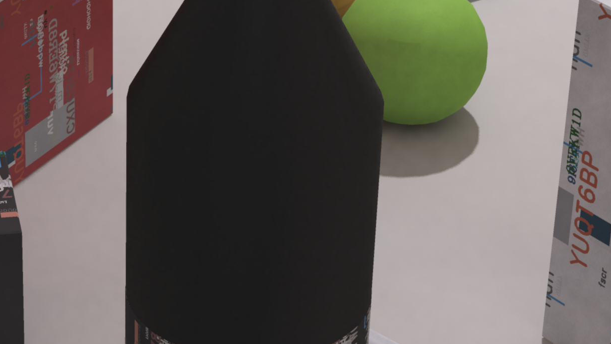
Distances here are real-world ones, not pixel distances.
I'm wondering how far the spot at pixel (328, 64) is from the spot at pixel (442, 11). 453 mm
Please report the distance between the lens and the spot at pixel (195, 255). 835 mm
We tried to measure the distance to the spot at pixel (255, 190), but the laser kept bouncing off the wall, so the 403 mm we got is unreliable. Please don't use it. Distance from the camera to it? 817 mm
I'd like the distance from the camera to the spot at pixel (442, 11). 1267 mm
